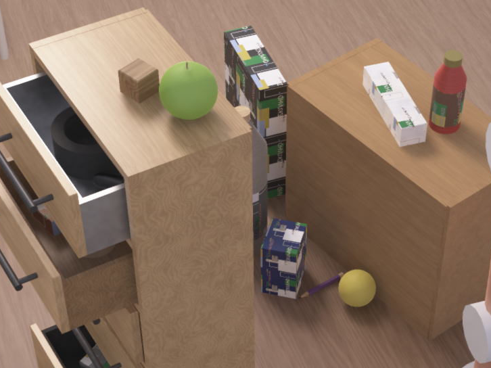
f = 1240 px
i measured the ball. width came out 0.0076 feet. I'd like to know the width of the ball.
I think there's been a mix-up: it looks like 0.2 feet, not 0.0076 feet.
